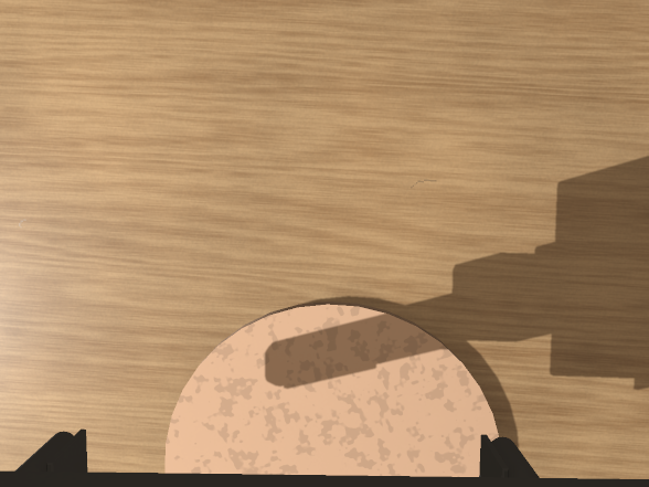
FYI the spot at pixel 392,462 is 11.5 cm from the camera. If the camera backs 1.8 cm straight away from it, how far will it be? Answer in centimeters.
That comes to 13.3 cm.

